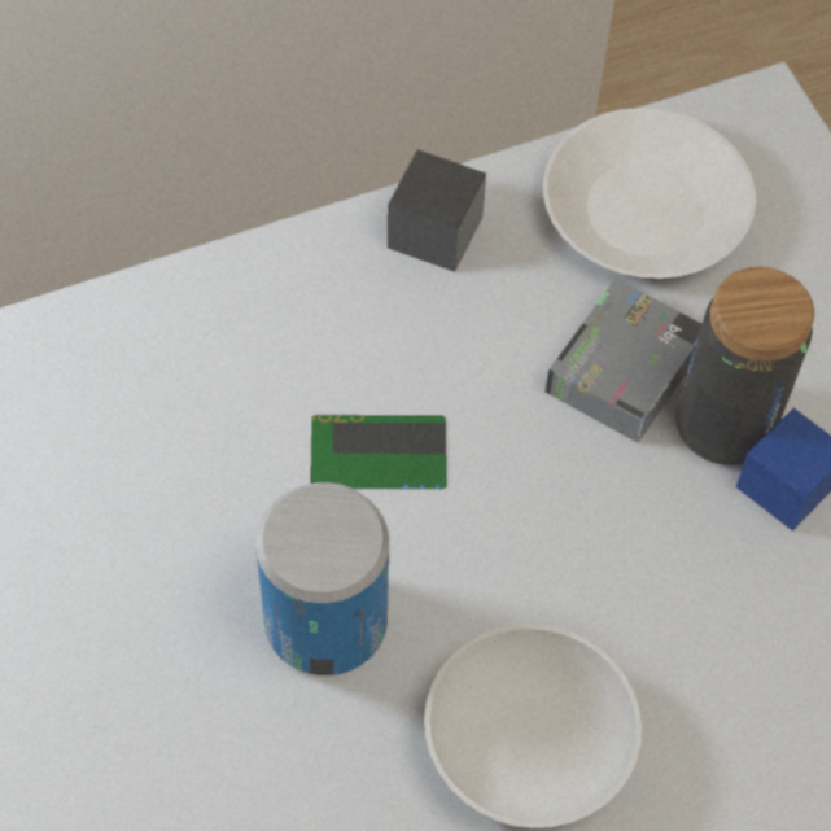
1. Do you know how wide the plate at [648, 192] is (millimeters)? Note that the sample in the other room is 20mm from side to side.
Probably around 141mm.
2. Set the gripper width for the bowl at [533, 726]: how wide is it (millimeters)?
Just about 120mm.
